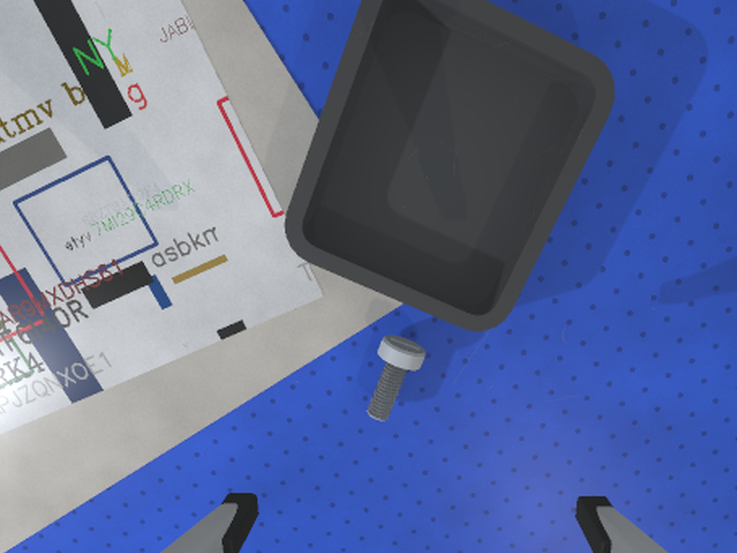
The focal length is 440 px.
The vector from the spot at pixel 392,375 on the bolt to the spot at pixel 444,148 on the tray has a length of 9.1 cm.
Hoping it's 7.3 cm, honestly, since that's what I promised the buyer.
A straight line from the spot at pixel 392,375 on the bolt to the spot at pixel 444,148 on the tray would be 9.1 cm long.
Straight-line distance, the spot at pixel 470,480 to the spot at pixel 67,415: 18.7 cm.
